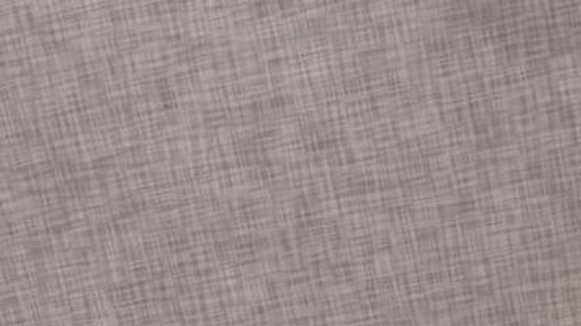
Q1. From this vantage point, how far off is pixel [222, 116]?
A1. 11.6 inches.

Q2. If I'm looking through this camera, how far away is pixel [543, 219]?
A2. 11.8 inches.

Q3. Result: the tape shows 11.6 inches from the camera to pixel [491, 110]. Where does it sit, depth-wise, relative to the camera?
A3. 11.6 inches.

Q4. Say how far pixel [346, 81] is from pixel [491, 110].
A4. 2.5 inches.

